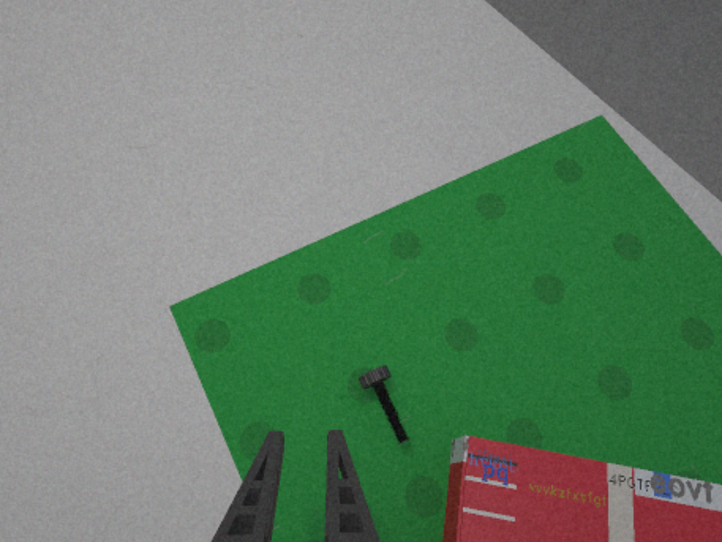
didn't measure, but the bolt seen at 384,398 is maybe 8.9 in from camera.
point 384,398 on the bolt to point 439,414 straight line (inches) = 0.9
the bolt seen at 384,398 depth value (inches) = 7.5
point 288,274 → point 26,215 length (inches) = 4.5
